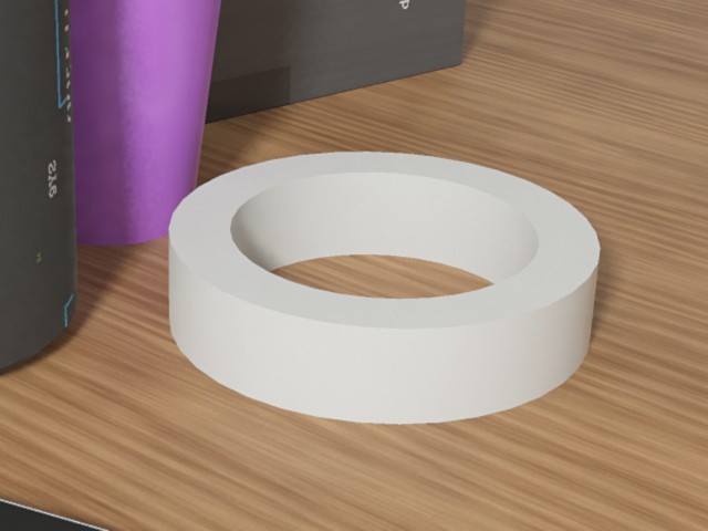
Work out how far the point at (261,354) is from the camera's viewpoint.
39.5 cm
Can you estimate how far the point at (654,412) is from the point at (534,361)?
3 cm
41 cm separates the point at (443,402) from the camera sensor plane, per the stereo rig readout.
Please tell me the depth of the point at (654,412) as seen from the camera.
42.1 cm
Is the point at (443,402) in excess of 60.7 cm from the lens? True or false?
false
